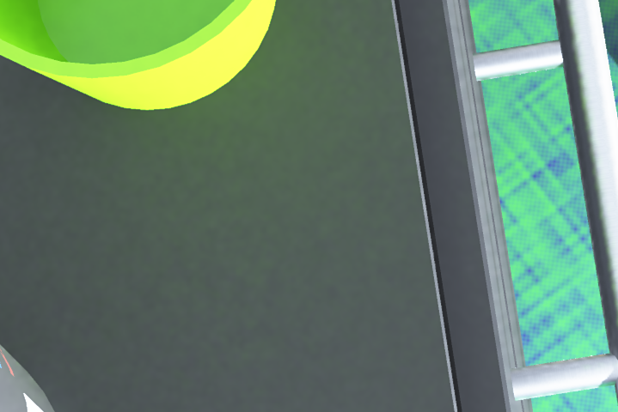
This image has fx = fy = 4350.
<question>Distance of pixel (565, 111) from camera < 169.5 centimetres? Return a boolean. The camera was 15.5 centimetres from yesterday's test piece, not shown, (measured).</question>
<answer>True.</answer>
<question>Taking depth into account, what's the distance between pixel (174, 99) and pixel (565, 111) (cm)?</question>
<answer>34.3</answer>
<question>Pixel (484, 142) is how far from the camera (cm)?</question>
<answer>118.9</answer>
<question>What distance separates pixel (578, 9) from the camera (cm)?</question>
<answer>107</answer>
